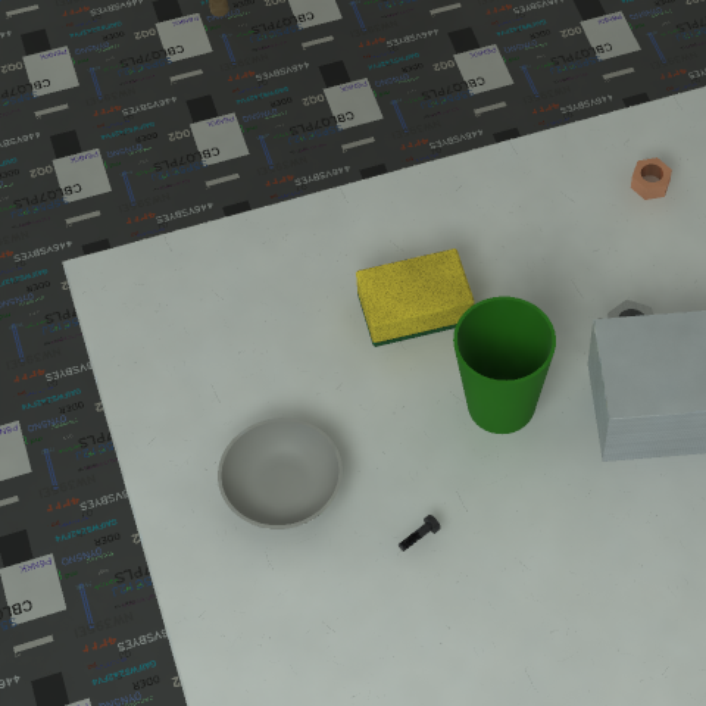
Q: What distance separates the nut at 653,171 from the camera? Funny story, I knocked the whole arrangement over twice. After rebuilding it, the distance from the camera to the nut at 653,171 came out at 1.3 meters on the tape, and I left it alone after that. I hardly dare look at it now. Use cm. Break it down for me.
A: Distance from the camera = 130.0 cm (your figure)
No estimate is needed, so the answer is 130.0 cm.
